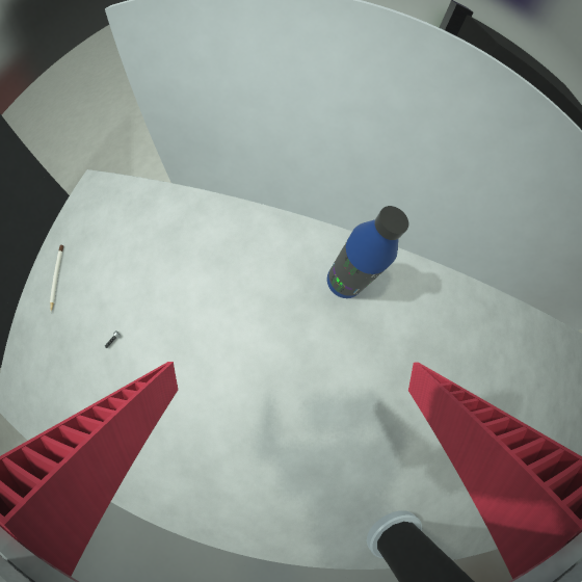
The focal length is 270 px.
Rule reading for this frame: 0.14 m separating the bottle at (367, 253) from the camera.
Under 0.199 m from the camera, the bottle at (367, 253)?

yes

